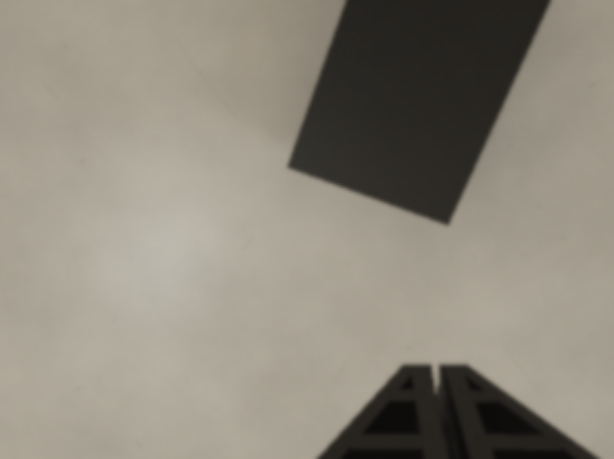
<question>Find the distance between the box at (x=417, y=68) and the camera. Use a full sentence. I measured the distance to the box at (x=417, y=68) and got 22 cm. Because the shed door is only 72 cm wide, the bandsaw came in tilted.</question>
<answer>The range from the camera to the box at (x=417, y=68) is 22 cm.</answer>
